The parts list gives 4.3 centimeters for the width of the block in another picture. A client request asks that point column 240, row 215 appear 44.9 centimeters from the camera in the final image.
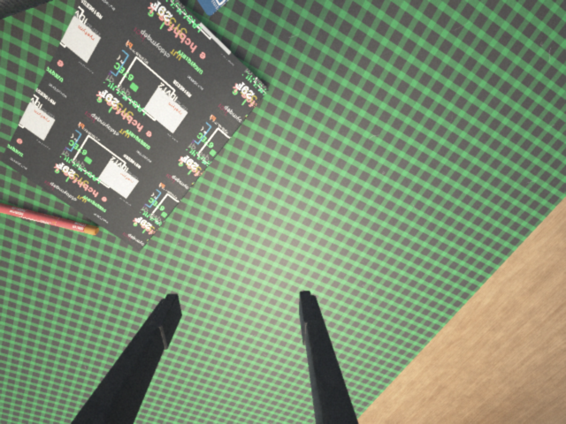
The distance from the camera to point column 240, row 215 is 25.8 centimeters.
